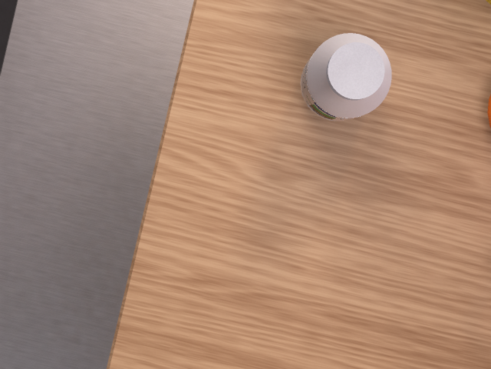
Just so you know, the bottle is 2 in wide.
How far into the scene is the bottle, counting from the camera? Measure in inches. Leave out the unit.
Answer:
25.1
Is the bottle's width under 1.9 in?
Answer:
no
